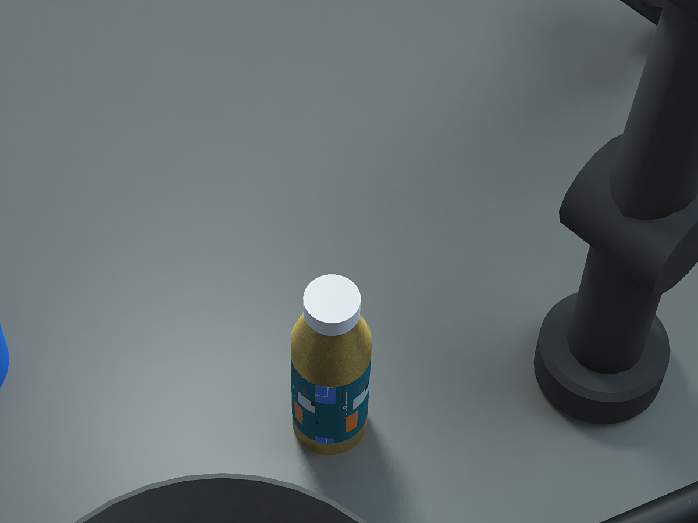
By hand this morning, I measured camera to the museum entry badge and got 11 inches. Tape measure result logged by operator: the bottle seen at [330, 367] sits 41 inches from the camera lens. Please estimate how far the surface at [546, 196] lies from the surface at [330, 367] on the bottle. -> about 12 inches
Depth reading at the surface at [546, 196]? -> about 50 inches
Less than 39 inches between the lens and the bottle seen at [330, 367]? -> no
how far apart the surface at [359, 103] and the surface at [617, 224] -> about 14 inches
